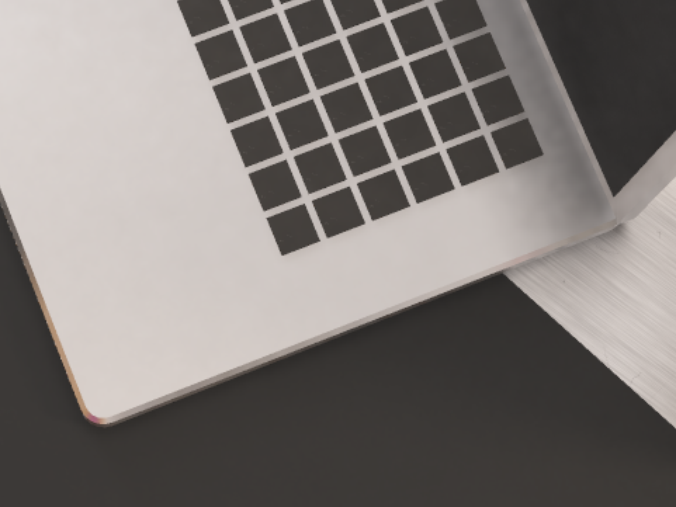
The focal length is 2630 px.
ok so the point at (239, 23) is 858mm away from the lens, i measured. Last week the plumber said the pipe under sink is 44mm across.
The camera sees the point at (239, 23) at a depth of 858mm.
